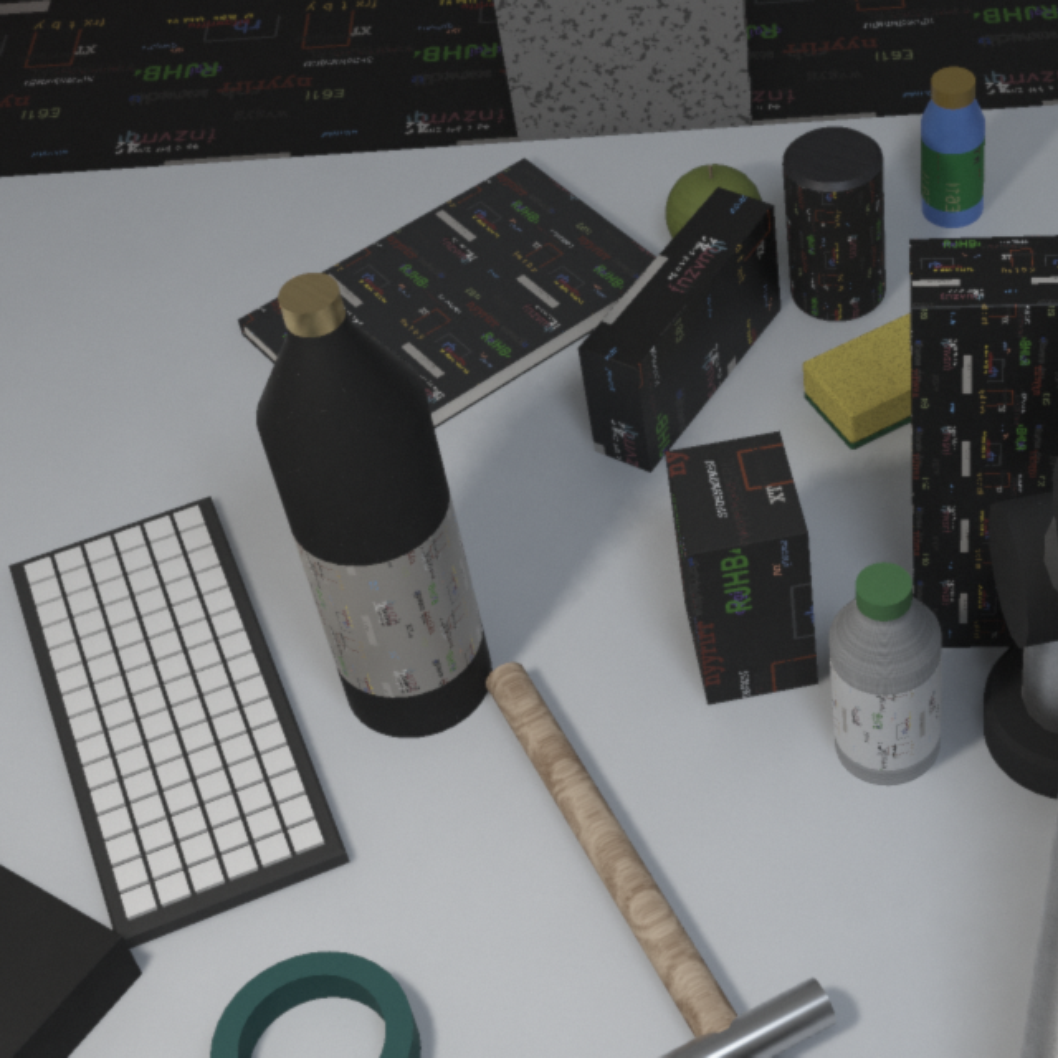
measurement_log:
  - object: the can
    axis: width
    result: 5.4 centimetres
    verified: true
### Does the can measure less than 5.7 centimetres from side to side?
yes

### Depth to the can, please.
around 122.3 centimetres

